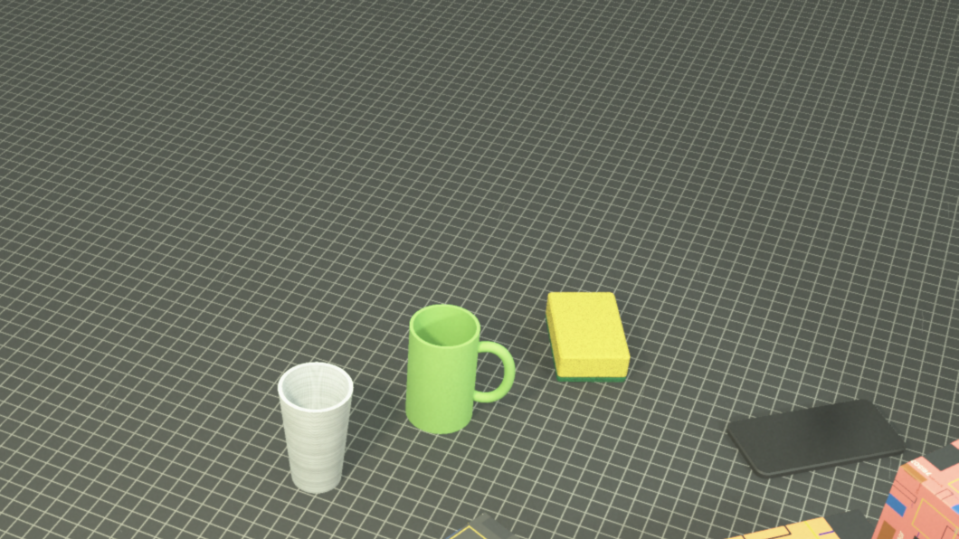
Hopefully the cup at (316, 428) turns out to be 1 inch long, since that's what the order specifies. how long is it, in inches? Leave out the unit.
5

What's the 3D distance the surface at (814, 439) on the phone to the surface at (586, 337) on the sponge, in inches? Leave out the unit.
9

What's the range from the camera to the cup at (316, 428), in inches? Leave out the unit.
46

